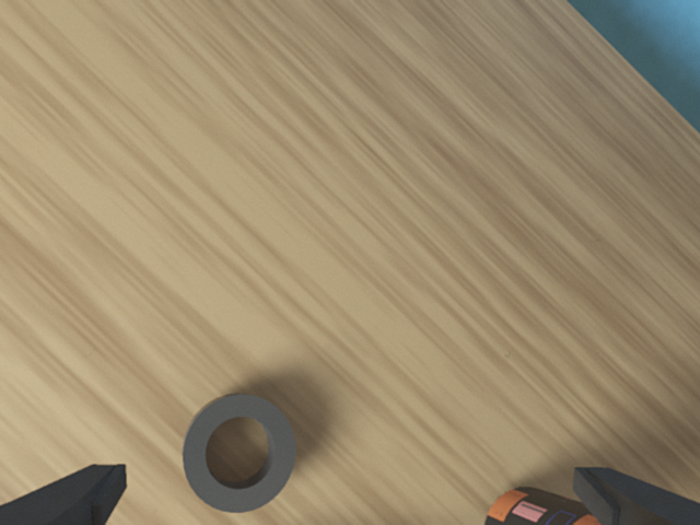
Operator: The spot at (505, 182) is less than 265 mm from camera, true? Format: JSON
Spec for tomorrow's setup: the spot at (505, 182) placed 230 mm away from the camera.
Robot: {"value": false}
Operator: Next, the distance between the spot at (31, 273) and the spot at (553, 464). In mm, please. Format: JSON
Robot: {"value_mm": 296}
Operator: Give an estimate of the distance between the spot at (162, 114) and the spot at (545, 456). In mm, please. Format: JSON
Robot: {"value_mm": 285}
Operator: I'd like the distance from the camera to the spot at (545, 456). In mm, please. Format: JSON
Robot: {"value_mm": 316}
